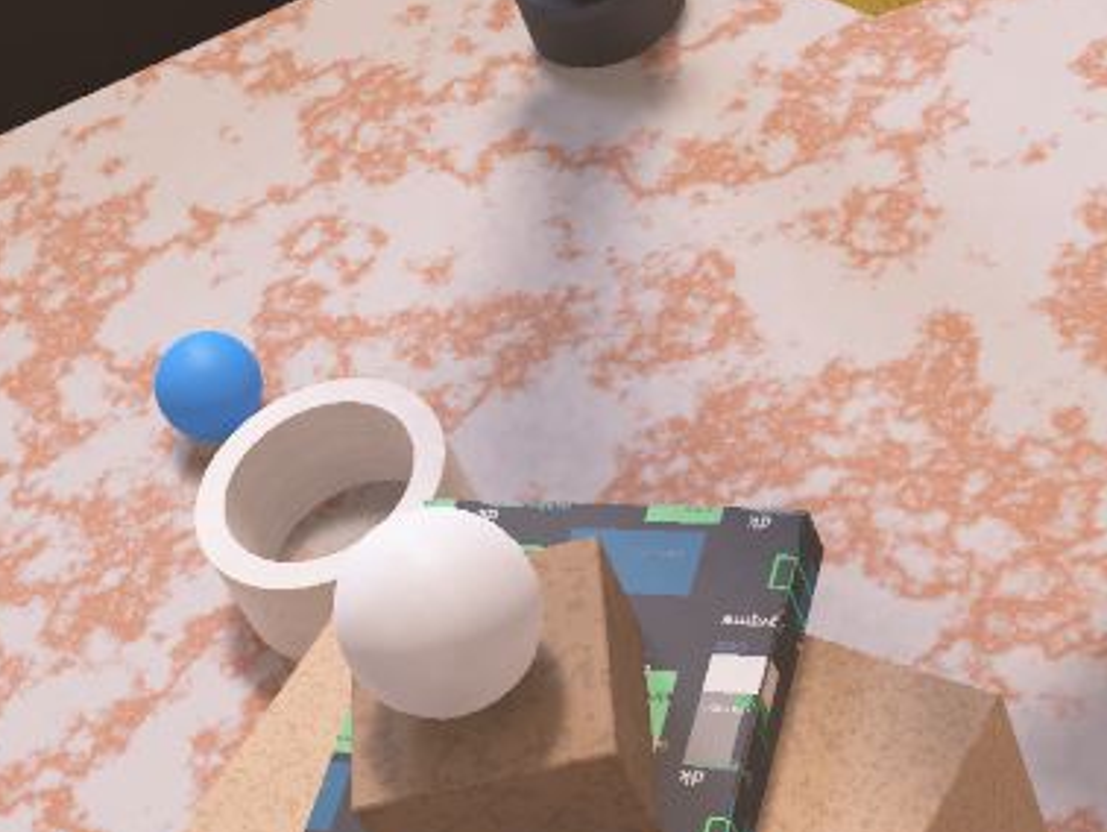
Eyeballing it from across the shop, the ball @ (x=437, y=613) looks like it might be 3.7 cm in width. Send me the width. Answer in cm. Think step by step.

Depth ~ 68.0 cm
Edge pixels: (335, 612), (540, 612)
Size in pixels = 540 - 335 = 205 px
Focal length ~ 2580 px
Physical size = depth * size in pixels / focal length = 68.0 * 205 / 2580 = 5.4 cm
